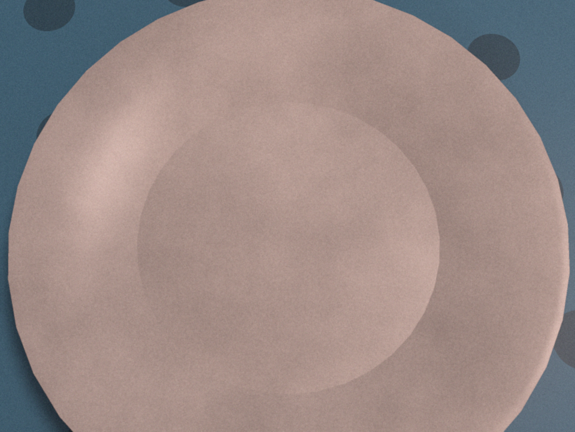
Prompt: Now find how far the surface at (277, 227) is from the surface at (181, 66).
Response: about 6.7 cm

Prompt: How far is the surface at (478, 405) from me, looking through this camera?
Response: about 23.5 cm

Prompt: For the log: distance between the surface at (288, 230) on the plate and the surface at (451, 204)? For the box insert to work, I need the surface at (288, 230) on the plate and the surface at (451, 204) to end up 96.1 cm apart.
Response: about 5.6 cm

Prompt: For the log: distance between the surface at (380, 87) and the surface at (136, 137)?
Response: about 8.8 cm

